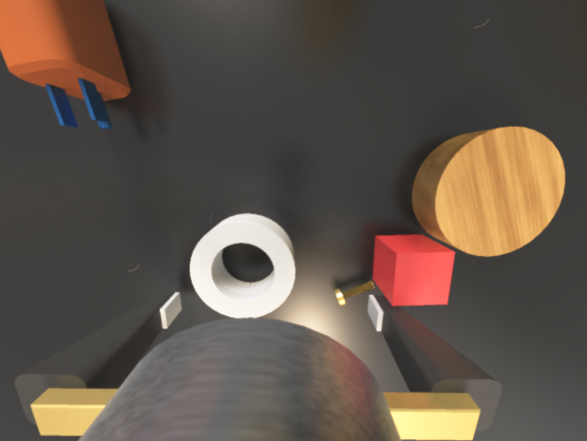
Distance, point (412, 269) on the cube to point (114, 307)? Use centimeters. Close to 17.1 centimeters.
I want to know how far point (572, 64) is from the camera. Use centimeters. 11.3 centimeters.
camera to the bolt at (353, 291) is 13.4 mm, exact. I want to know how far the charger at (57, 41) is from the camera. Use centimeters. Approximately 7.7 centimeters.
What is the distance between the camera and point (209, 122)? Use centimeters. 11.7 centimeters from the camera.
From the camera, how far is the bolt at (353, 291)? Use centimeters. That 13.4 mm doesn't fit this picture. I'd estimate 13.4 centimeters.
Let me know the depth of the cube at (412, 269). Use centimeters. The camera is 10.8 centimeters from the cube at (412, 269).
